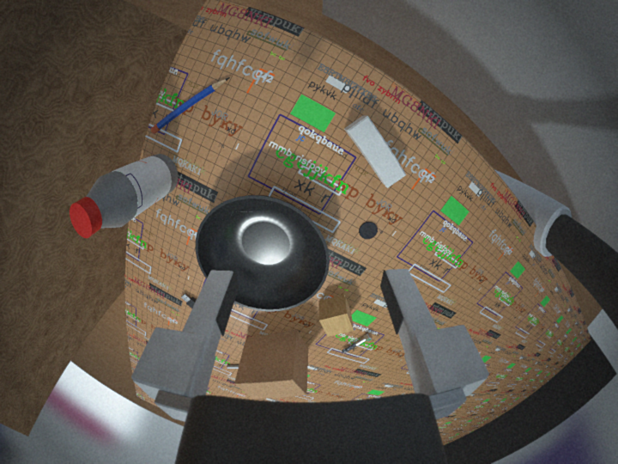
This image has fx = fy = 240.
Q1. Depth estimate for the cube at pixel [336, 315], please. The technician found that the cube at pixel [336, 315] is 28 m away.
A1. It looks closer to 28.3 cm, so I'd double-check that 28 m.

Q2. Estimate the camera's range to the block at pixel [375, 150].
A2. 20.2 cm.

